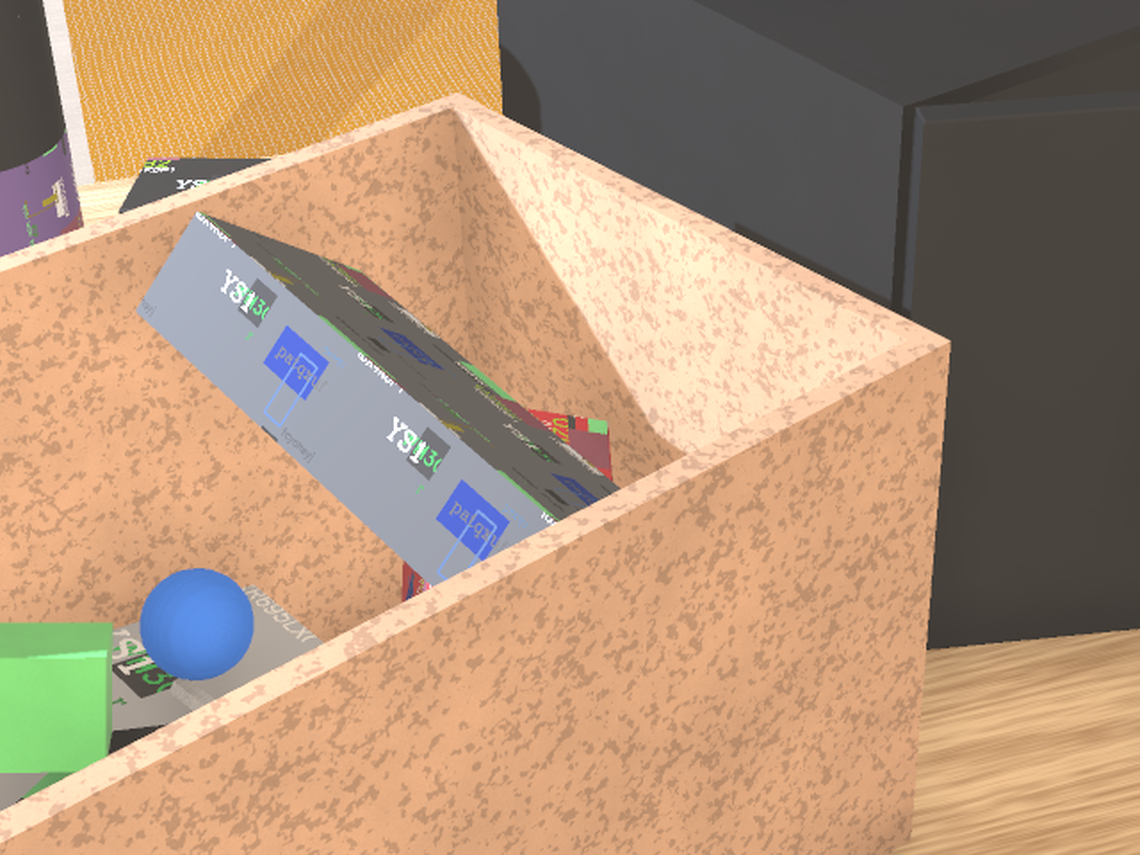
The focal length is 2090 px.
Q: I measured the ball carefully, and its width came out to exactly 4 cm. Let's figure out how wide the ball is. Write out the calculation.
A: Physical size = 4.0 cm (from the question)
No estimate is needed, so the answer is 4.0 cm.
